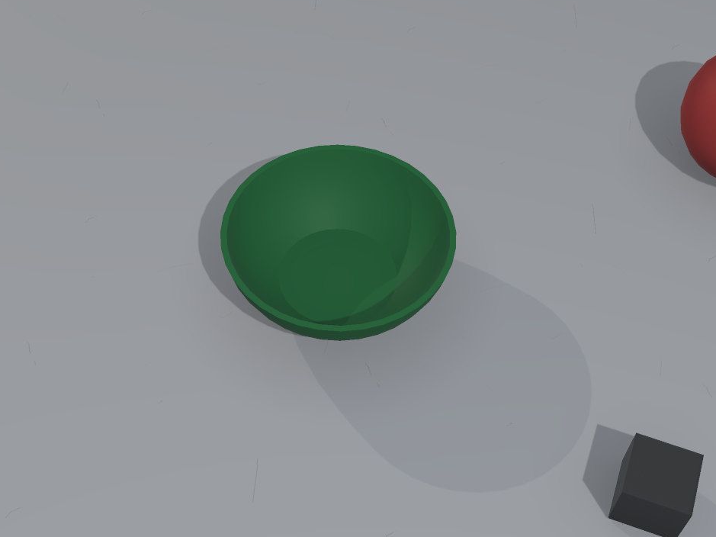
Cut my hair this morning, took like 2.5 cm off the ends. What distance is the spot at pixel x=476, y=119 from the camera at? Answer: Approximately 61 cm
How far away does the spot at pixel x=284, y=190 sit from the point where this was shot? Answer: Approximately 54.4 cm
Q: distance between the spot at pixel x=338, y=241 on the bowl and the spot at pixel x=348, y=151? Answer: Approximately 4.6 cm
